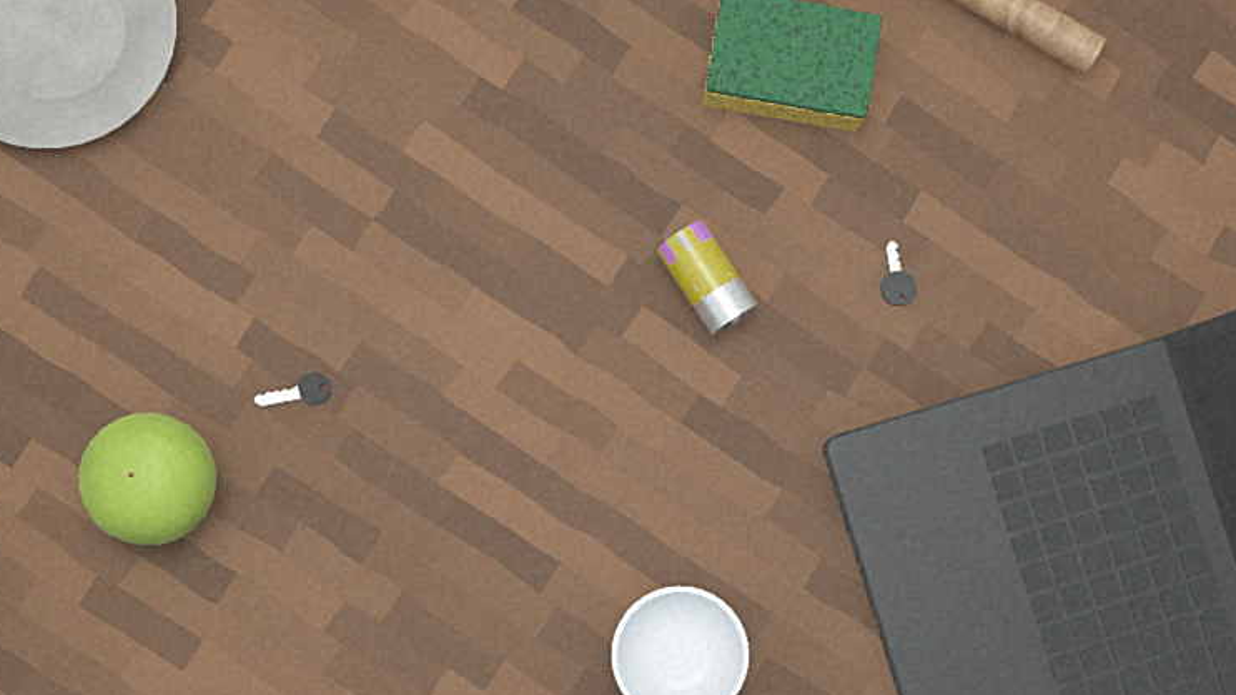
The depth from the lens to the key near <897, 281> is 39.7 inches.
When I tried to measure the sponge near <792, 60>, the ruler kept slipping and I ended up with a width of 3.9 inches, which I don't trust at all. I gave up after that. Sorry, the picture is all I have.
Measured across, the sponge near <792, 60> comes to 3.8 inches.
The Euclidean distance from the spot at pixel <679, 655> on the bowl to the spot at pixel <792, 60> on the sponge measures 14.2 inches.
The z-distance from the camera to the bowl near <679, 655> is 38.8 inches.
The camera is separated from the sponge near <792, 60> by 38.6 inches.
